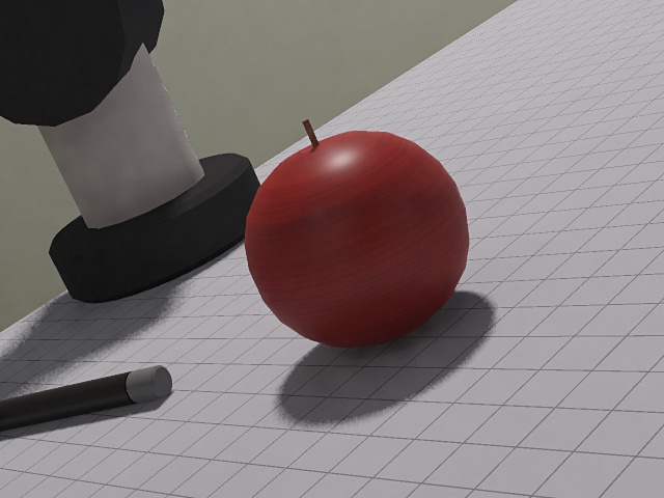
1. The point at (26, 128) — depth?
About 352.6 centimeters.
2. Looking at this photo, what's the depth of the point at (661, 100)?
About 62.8 centimeters.
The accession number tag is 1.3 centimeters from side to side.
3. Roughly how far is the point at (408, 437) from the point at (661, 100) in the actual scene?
About 29.3 centimeters.
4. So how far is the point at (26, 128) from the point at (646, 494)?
About 335.4 centimeters.
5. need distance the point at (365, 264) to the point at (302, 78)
About 292.5 centimeters.
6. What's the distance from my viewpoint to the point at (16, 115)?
About 67.5 centimeters.
